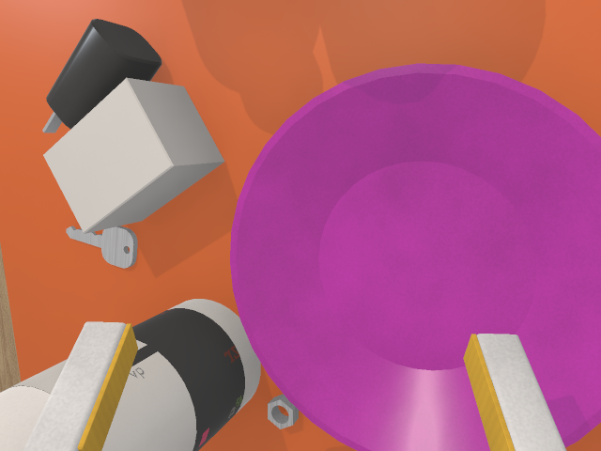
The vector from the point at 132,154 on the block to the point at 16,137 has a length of 12.2 centimetres.
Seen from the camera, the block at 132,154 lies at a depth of 19.5 centimetres.
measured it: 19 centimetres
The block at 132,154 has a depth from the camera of 19 centimetres.
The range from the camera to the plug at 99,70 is 19.9 centimetres.
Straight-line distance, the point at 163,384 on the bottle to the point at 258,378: 6.2 centimetres.
